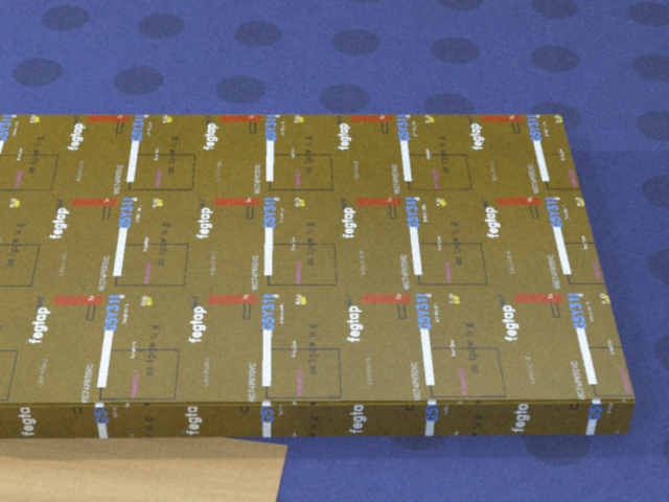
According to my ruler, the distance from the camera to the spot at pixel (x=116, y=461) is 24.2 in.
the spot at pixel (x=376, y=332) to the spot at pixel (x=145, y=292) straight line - 4.6 in
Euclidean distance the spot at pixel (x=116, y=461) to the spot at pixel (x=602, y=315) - 9.6 in
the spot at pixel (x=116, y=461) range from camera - 24.2 in
